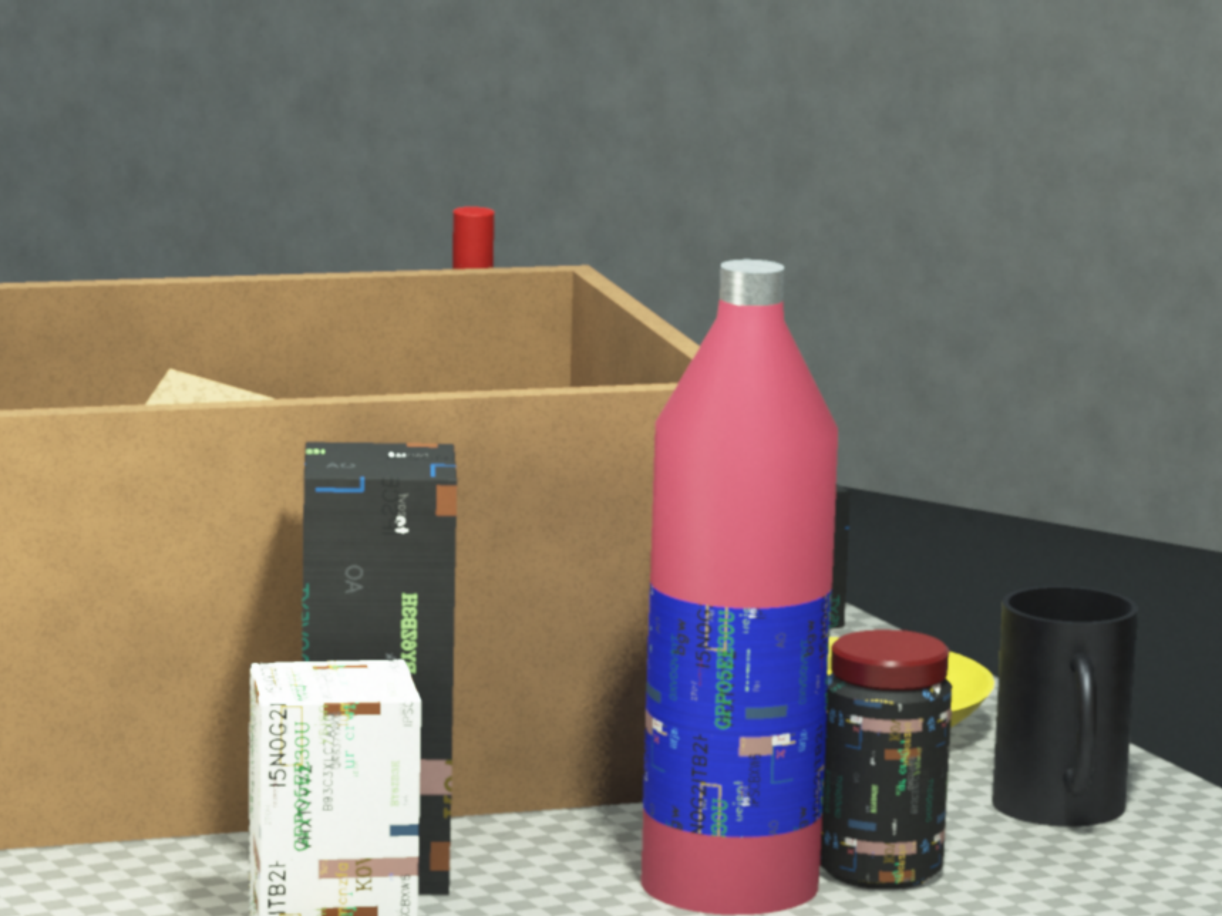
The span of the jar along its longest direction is 0.13 metres.
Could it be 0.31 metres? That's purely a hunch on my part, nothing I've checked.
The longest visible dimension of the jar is 0.13 metres.
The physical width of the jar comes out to 0.06 metres.
